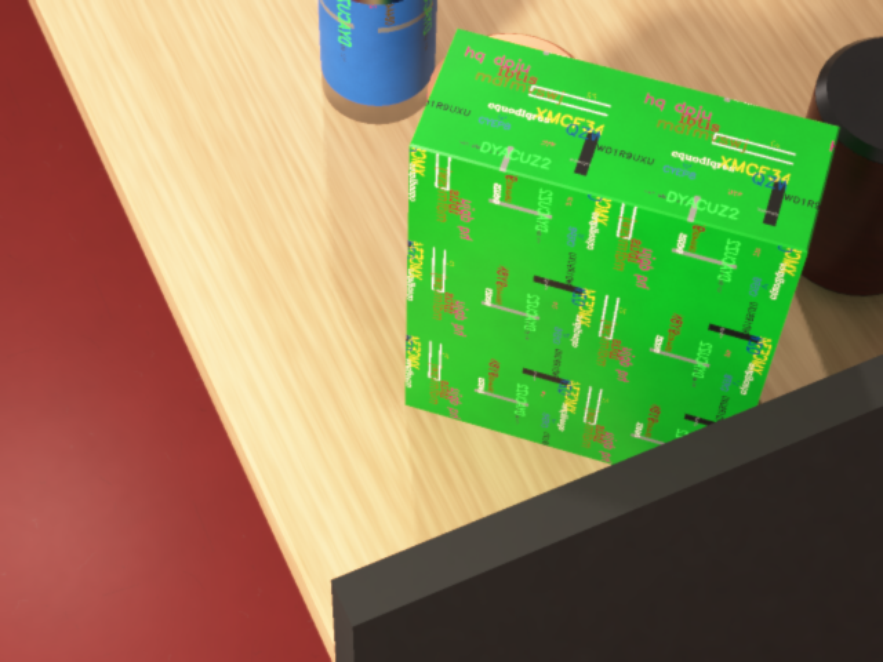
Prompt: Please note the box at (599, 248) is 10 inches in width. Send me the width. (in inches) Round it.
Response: 10 inches.

